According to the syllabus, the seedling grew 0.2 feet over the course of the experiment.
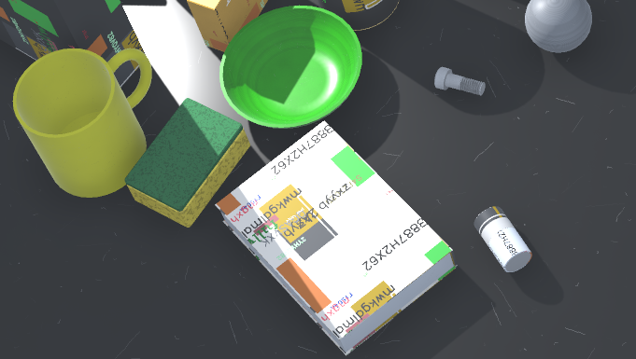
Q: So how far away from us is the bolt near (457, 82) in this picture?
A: 6.1 feet
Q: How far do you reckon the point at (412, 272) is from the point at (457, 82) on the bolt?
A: 0.6 feet
